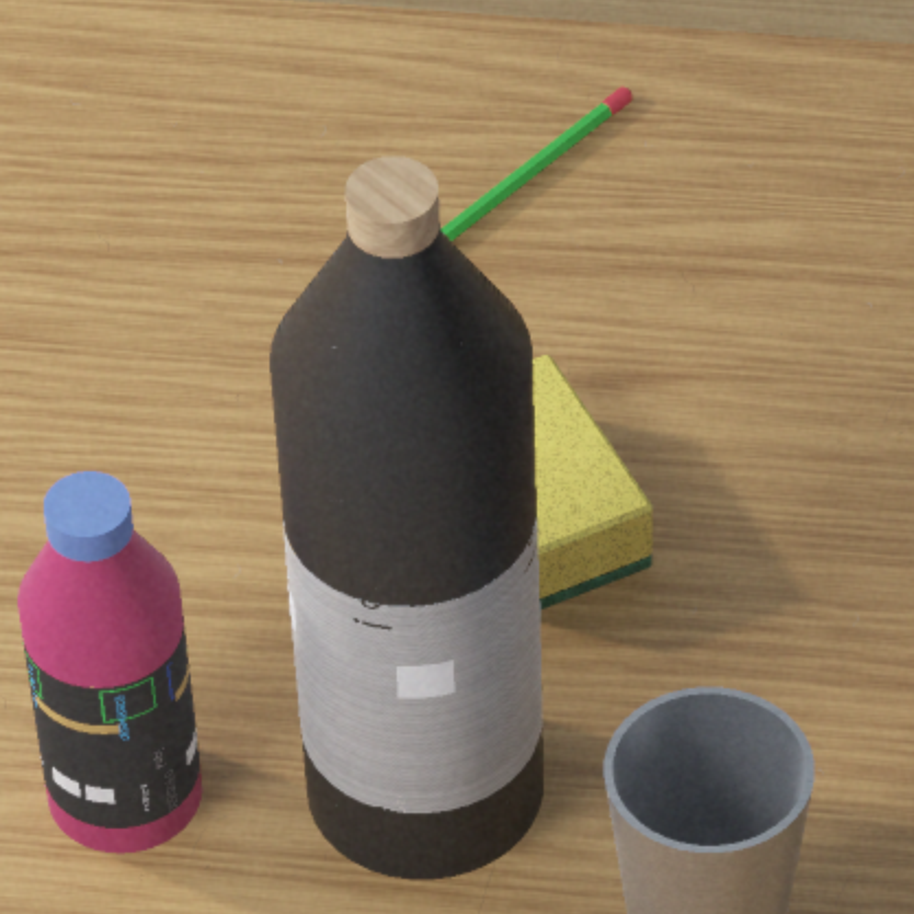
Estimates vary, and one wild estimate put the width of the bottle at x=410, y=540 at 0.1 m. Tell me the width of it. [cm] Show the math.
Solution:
Depth ≈ 176.0 cm
Opposite edges: (282, 524), (536, 510)
Size in the image = √((536 − 282)² + (524 − 510)²) = 254 px
Focal length ≈ 5170 px
True size = depth × size in the image / focal length = 176.0 × 254 / 5170 = 8.6 cm
